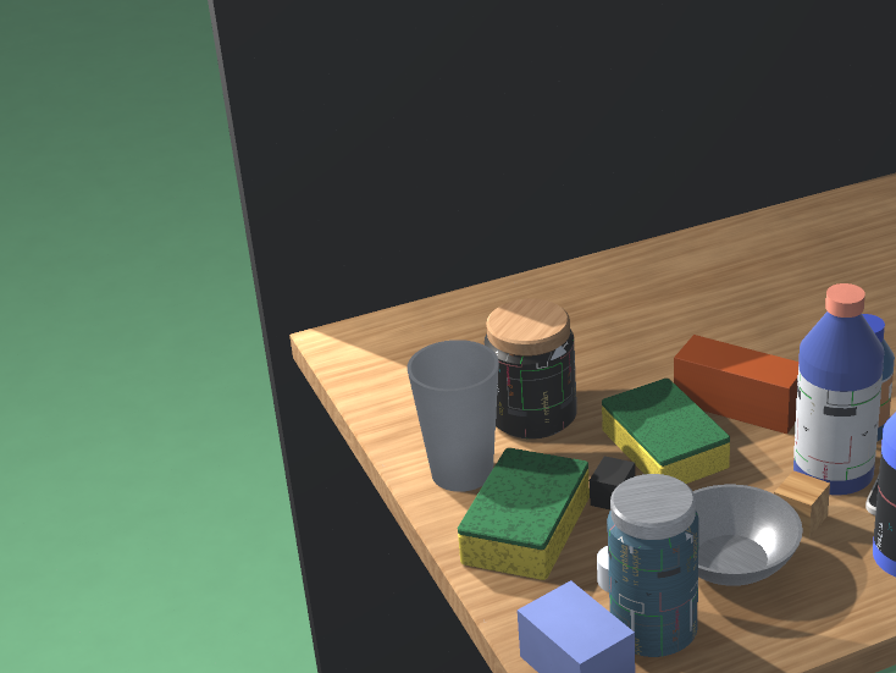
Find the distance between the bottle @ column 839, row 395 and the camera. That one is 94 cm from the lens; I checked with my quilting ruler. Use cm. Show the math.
Distance from the camera = 94.0 cm (given)
So the depth is 94.0 cm.
